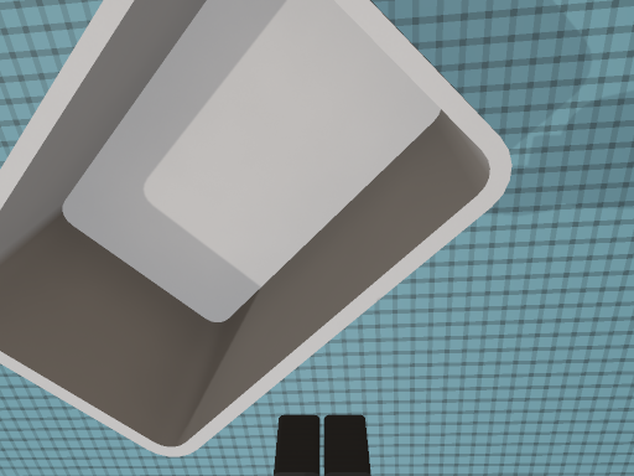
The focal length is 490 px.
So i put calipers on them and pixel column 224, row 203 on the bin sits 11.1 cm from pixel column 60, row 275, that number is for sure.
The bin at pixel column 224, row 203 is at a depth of 32.8 cm.
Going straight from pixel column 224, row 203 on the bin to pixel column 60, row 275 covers 11.1 cm.
